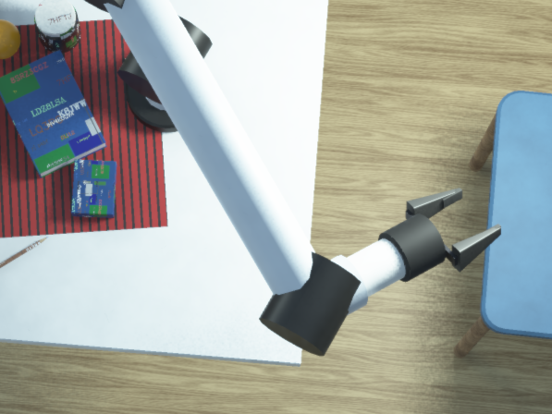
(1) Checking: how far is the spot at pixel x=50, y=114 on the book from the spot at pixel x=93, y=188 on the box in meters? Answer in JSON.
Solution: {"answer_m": 0.14}
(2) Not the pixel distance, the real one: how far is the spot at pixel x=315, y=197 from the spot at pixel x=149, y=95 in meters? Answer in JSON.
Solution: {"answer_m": 0.91}
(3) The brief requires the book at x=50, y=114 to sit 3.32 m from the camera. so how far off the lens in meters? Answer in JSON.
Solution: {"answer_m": 3.14}
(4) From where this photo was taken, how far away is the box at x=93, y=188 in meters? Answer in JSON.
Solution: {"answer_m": 3.12}
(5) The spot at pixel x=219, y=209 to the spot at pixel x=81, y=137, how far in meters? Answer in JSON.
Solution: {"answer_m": 0.25}
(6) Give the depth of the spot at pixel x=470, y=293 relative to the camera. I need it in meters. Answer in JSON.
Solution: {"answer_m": 3.83}
